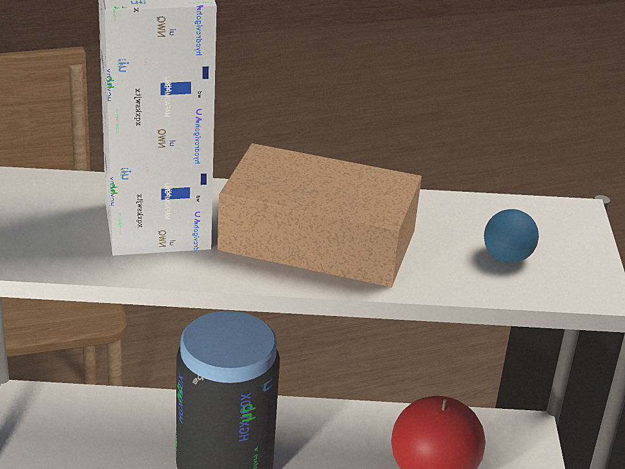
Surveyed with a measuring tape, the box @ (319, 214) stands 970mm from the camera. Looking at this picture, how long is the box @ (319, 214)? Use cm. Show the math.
Depth ≈ 97.0 cm, as given
Edge pixels: (219, 194), (413, 233)
Span in pixels = √((413 - 219)² + (233 - 194)²) = 198 px
Focal length ≈ 1330 px
Physical span = depth · span in pixels / focal length = 97.0 · 198 / 1330 = 14.4 cm
